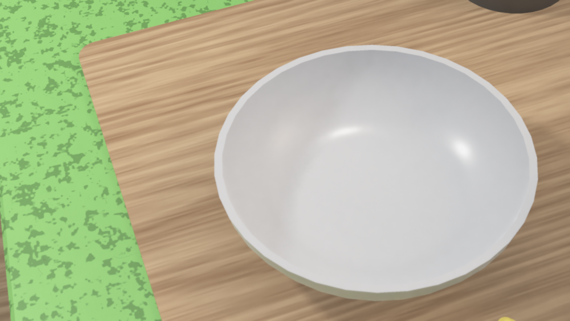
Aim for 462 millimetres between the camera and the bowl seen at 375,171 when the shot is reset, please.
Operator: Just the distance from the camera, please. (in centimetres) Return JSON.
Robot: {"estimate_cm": 40.5}
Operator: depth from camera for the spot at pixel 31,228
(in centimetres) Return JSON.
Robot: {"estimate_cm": 40.1}
